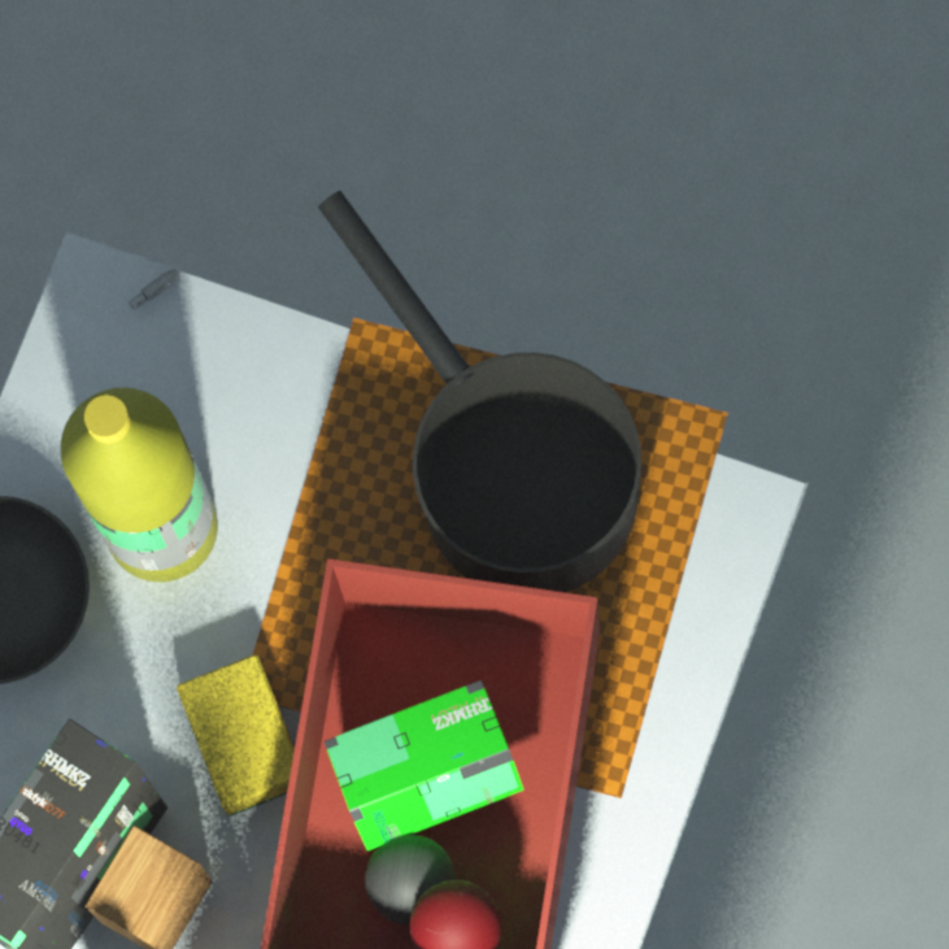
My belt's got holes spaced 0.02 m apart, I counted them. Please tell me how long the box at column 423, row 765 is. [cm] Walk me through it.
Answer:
Distance ≈ 275.5 cm
Endpoints: (345, 796), (503, 734)
Span in pixels = √((503 − 345)² + (796 − 734)²) = 170 px
Focal length ≈ 3800 px
Real span = distance × span in pixels / focal length = 275.5 × 170 / 3800 = 12.3 cm
